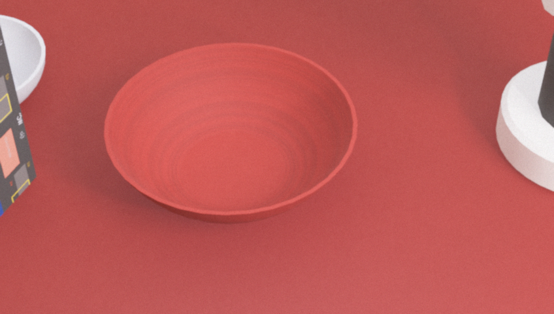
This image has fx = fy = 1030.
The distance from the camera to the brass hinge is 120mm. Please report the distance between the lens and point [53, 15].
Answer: It's roughly 928mm from the lens.
